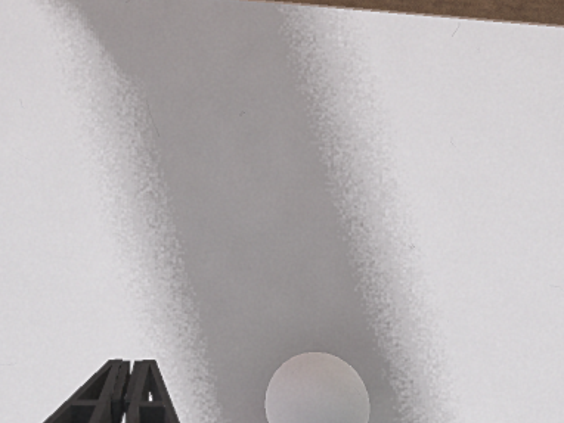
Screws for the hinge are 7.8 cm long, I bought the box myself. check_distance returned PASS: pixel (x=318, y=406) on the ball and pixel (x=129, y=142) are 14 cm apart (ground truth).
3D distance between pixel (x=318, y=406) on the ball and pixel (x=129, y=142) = 14 cm.
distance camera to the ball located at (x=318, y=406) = 22 cm.
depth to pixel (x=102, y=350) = 26 cm.
